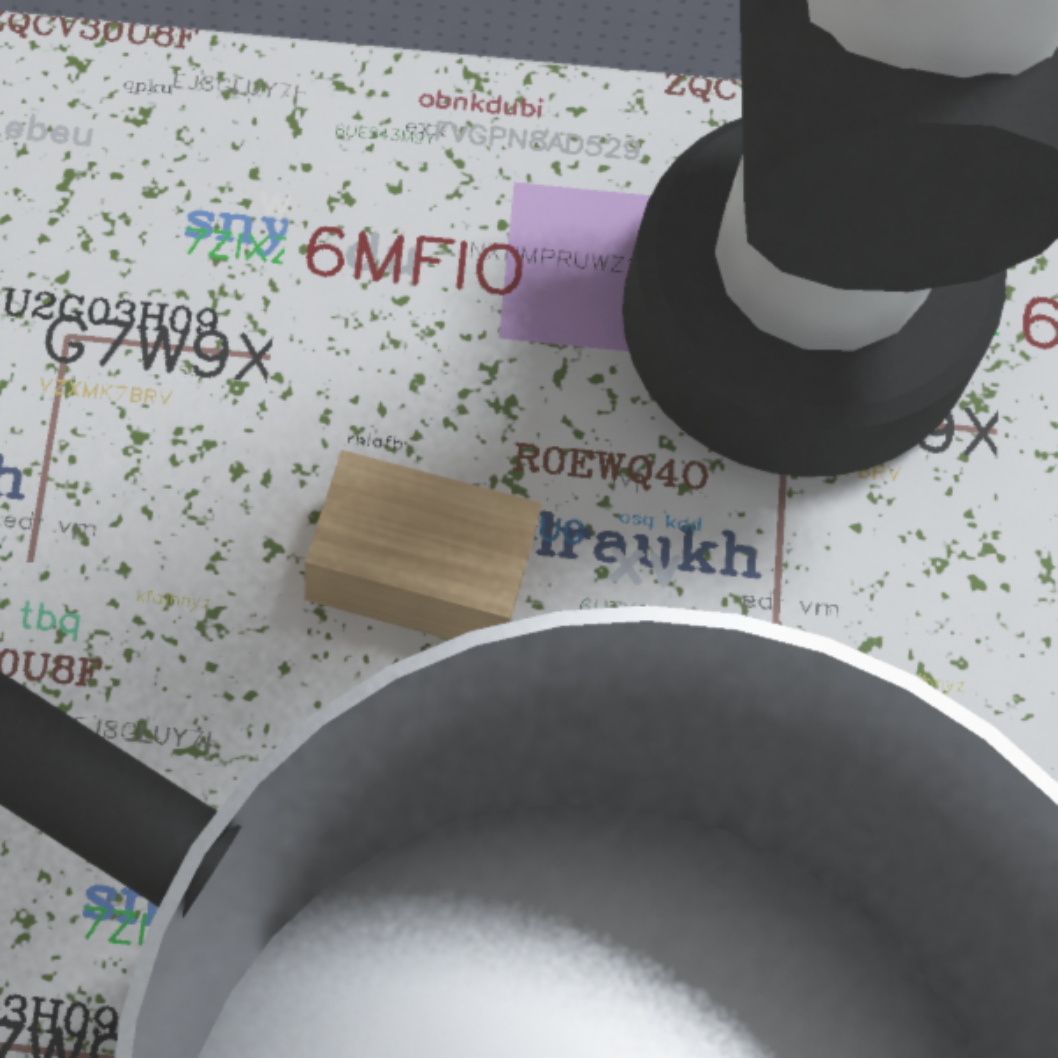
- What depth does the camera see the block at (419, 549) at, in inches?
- Estimated at 23.1 inches.
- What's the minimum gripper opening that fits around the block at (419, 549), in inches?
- Around 1.9 inches, I'd say.
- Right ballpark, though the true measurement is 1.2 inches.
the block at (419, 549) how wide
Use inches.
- 1.2 inches
